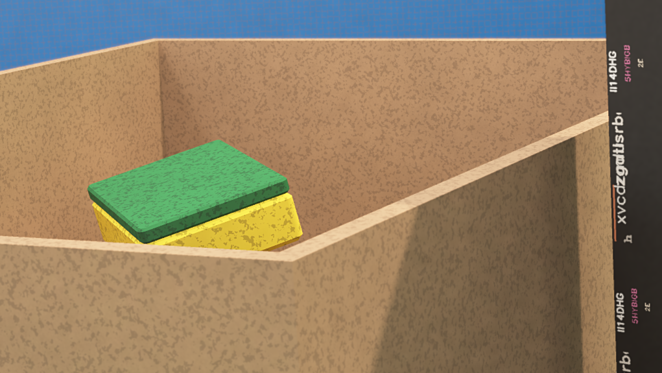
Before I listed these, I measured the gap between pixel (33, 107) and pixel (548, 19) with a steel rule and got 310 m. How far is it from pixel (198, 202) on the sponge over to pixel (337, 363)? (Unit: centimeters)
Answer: 28.9 centimeters.
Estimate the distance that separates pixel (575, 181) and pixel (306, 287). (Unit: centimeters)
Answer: 15.9 centimeters.
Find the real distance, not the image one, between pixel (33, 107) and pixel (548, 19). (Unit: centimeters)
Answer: 310 m can't be right. It looks like about 314.7 centimeters.
